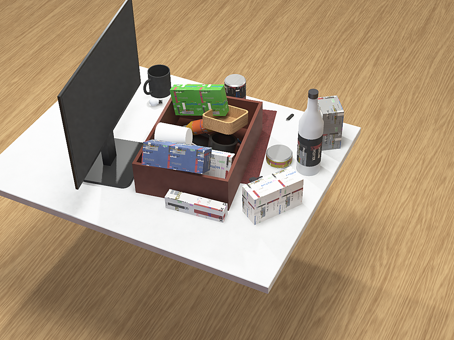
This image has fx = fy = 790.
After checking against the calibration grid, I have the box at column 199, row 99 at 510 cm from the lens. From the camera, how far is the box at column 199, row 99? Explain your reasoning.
Distance = 510.0 cm, as given
No estimate is needed, so the answer is 510.0 cm.
